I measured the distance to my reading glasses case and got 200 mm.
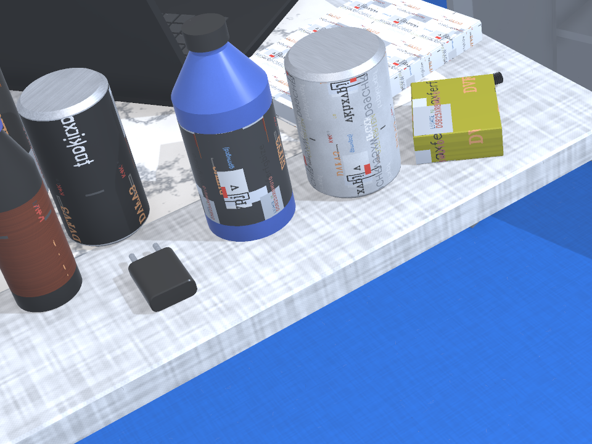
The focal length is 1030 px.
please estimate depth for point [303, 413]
It's about 1731 mm away.

